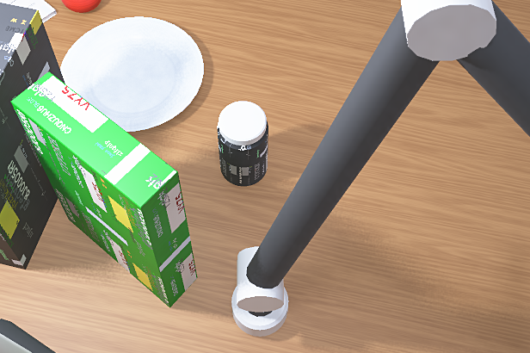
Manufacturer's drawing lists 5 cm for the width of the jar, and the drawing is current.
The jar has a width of 5 cm.
